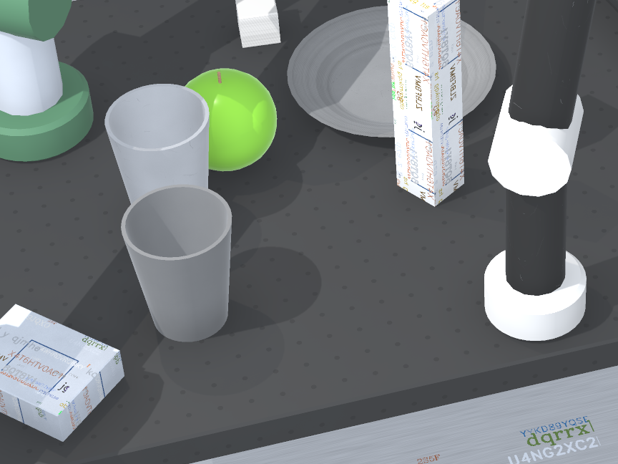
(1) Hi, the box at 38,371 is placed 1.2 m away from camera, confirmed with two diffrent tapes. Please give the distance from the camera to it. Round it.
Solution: Depth: 1.2 m.
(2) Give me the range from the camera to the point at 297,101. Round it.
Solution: Depth: 1.4 m.
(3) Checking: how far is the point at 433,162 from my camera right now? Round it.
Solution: The camera is 1.3 m from the point at 433,162.
